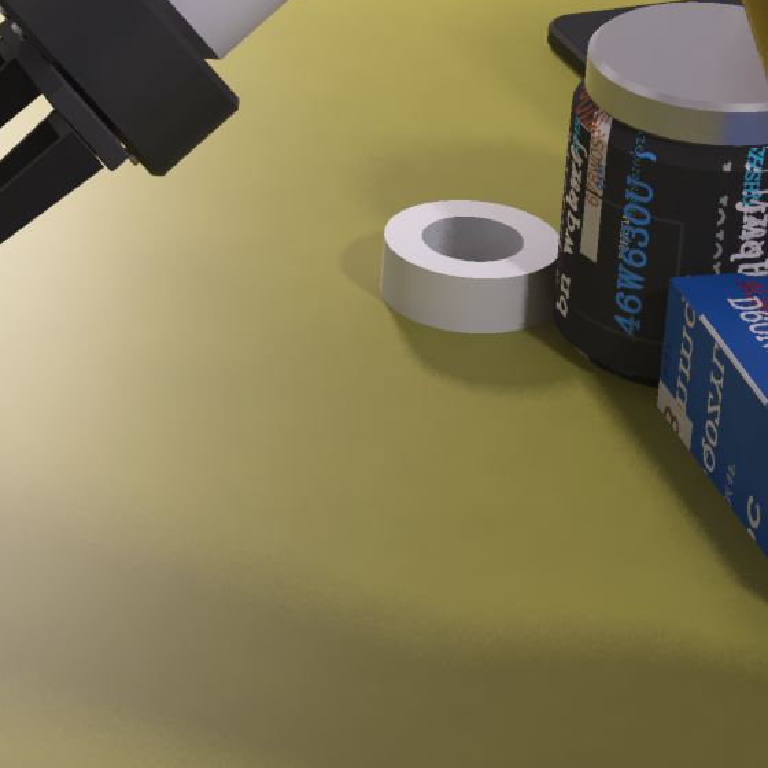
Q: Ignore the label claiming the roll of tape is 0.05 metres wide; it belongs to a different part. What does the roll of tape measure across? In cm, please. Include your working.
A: Distance ≈ 229.6 cm
Edge pixels: (383, 258), (554, 274)
Span in pixels = √((554 - 383)² + (274 - 258)²) = 172 px
Focal length ≈ 7400 px
True span = distance × span in pixels / focal length = 229.6 × 172 / 7400 = 5.3 cm
